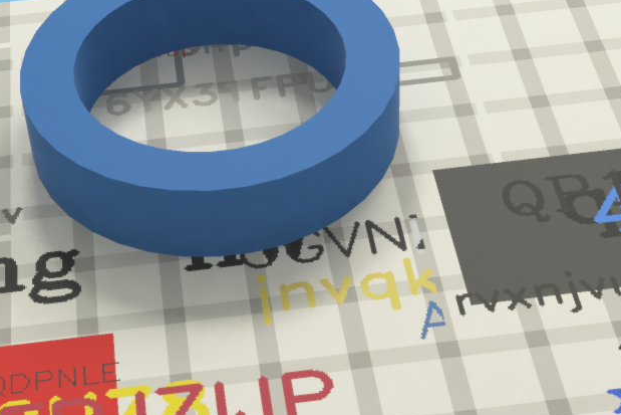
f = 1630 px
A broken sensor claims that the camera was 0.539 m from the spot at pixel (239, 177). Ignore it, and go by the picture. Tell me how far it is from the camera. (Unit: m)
Around 0.417 m
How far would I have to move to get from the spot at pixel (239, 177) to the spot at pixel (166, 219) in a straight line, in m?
Around 0.023 m
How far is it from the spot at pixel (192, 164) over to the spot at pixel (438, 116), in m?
Around 0.084 m
